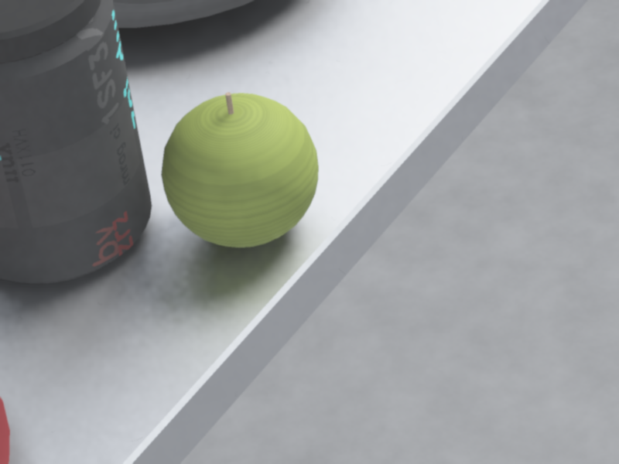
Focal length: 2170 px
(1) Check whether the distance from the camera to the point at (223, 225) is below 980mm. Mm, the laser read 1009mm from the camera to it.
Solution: Nope
